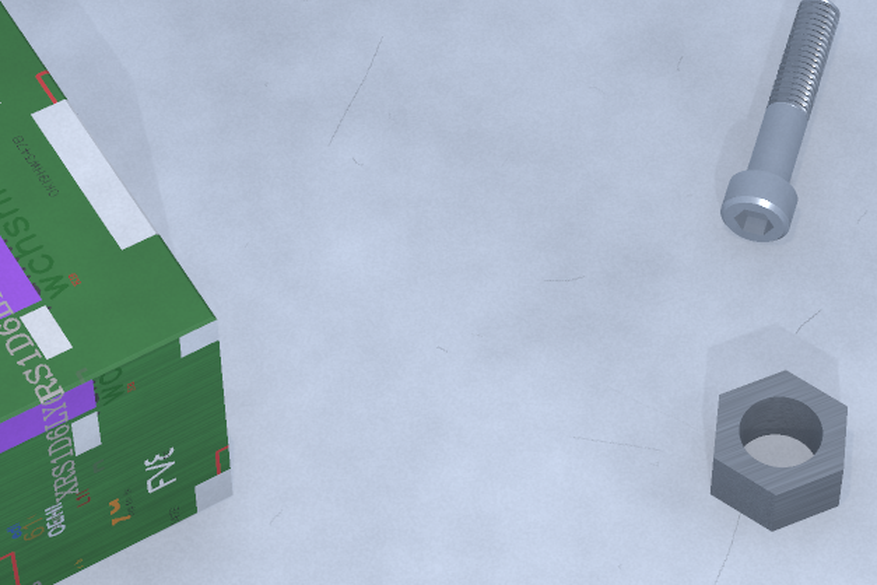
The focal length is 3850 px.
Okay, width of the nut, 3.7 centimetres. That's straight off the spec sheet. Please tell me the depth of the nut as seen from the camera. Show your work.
Physical size = 3.7 cm, as given
Edge pixels: (716, 444), (844, 456)
Apparent size = √((844 − 716)² + (456 − 444)²) = 129 px
Distance = focal length × physical size ÷ apparent size = 3850 × 3.7 ÷ 129 = 110.4 cm
